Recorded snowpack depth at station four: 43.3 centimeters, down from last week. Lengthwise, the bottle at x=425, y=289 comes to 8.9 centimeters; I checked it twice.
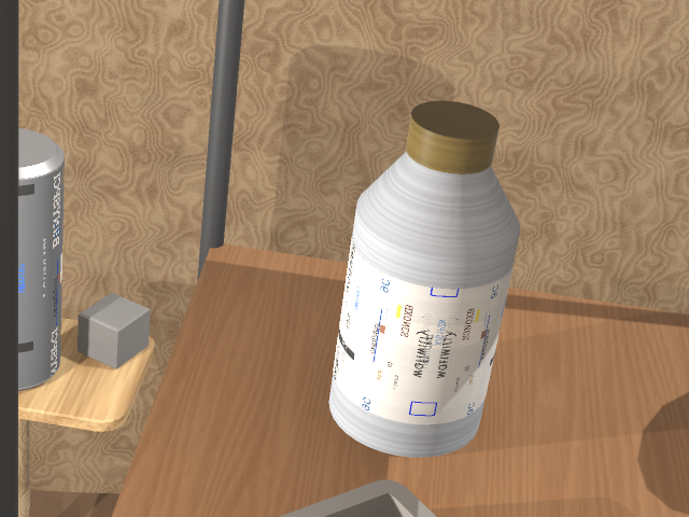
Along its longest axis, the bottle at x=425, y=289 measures 8.9 centimeters.
